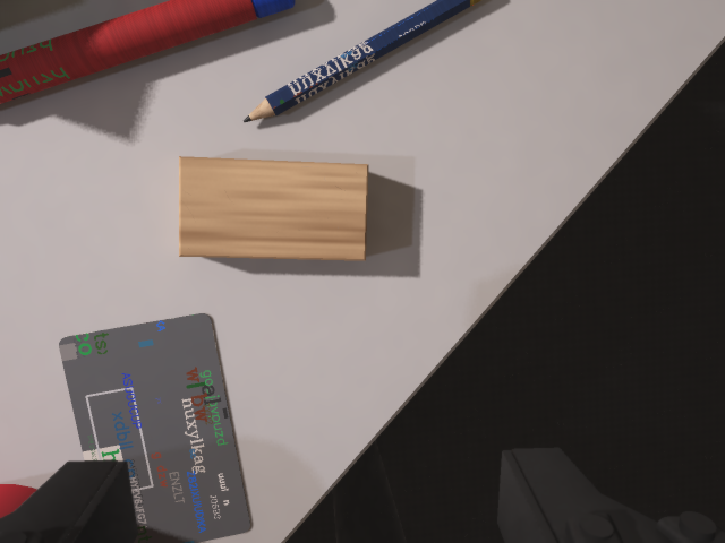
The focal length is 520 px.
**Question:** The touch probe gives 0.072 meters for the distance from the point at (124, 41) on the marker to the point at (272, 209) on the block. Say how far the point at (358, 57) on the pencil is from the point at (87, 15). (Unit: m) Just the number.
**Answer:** 0.094

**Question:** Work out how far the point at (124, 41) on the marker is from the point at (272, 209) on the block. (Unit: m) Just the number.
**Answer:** 0.072

